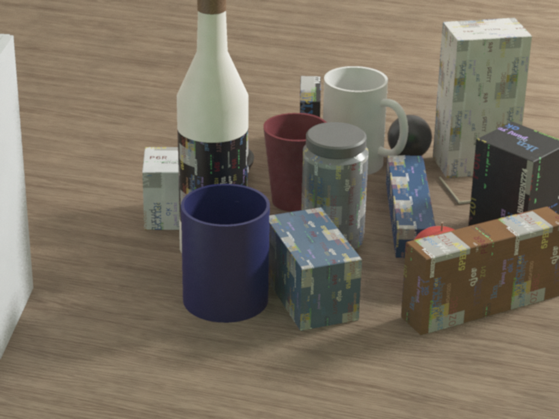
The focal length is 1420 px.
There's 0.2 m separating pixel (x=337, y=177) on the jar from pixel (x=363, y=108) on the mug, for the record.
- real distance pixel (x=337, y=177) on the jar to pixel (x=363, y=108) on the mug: 0.2 m.
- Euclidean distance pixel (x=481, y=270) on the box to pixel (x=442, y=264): 0.05 m.
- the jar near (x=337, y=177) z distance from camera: 1.5 m.
